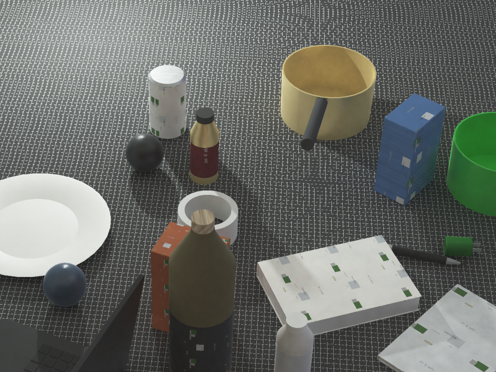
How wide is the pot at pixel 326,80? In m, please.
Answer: 0.16
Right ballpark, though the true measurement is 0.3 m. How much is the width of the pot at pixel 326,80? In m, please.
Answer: 0.3
